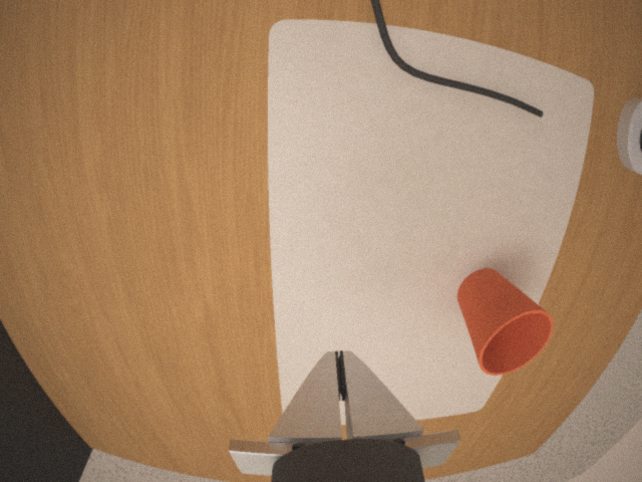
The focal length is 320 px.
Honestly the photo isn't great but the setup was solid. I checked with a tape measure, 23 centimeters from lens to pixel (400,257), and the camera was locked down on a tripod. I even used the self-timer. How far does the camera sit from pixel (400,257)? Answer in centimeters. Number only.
23
